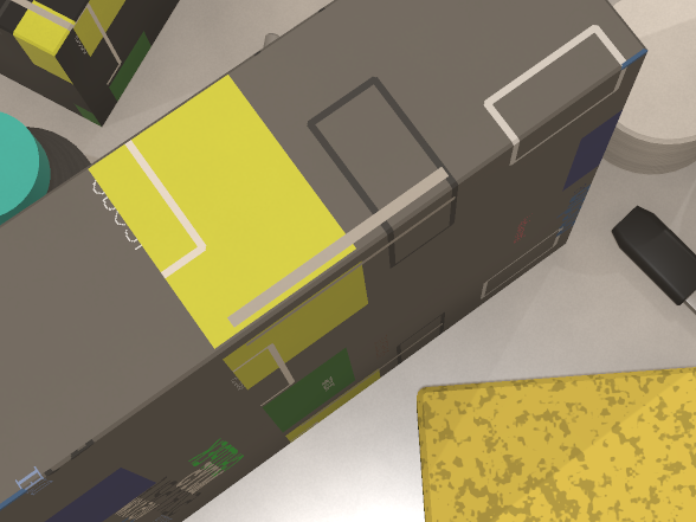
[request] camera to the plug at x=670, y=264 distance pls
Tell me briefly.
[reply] Close to 0.533 m.
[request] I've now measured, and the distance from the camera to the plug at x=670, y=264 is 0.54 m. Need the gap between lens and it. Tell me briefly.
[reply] 0.54 m from the camera.
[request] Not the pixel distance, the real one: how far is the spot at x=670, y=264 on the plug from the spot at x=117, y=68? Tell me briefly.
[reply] Straight line: 0.204 m.
